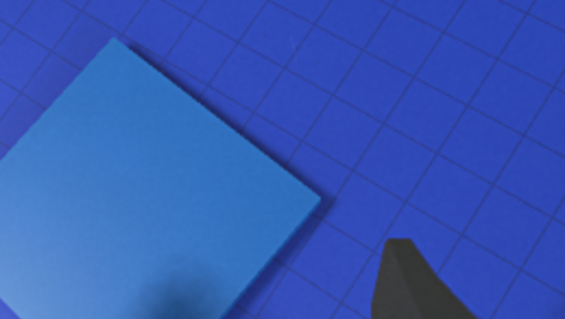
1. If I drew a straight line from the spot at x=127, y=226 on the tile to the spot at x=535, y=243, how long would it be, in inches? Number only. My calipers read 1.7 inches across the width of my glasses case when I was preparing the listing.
4.1
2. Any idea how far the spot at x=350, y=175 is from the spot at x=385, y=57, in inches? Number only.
1.4
